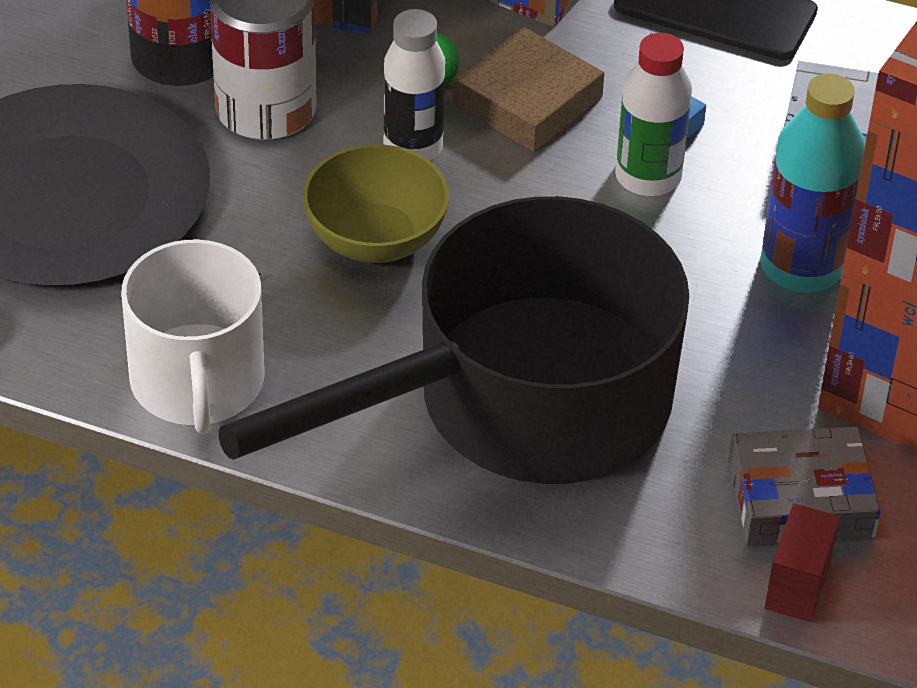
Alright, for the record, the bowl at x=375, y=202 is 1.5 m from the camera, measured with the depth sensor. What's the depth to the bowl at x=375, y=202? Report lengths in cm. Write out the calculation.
Distance from the camera = 150.0 cm (from the question)
There's nothing to calculate: the depth is 150.0 cm.
